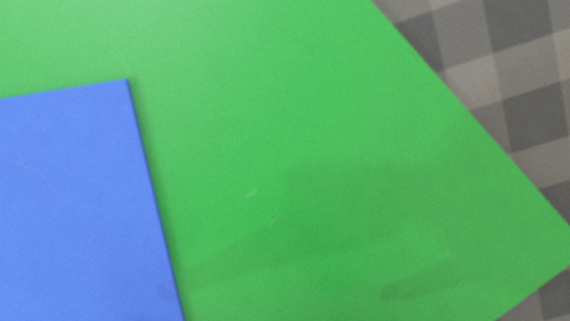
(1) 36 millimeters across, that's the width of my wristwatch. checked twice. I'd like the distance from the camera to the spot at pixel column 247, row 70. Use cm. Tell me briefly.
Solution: Roughly 10.5 cm.
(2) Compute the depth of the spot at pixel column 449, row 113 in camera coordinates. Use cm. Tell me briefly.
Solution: Around 10.8 cm.
